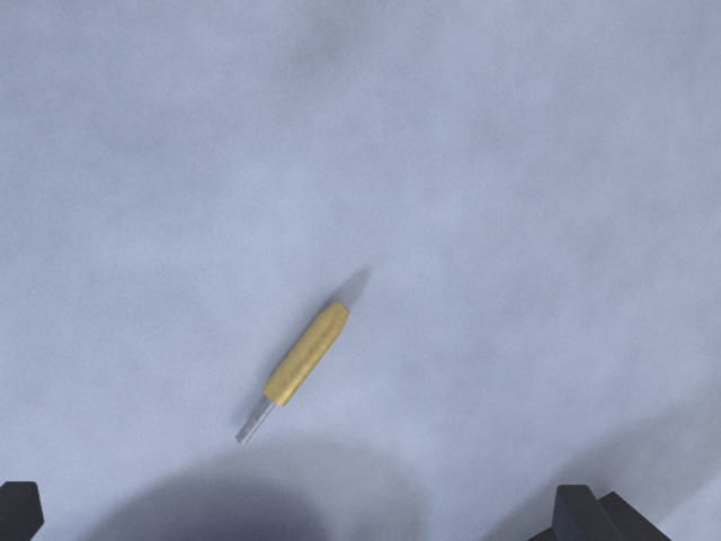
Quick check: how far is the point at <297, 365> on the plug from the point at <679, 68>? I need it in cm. My estimate is 18.1 cm.
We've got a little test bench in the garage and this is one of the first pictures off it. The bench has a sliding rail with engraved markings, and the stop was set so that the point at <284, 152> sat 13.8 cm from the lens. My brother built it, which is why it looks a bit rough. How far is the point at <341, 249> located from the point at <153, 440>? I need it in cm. Straight line: 8 cm.
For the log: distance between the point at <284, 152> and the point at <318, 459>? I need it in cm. I get 11.2 cm.
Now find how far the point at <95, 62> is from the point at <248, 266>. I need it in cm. Straight line: 6.2 cm.
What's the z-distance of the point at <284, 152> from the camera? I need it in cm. That's 13.8 cm.
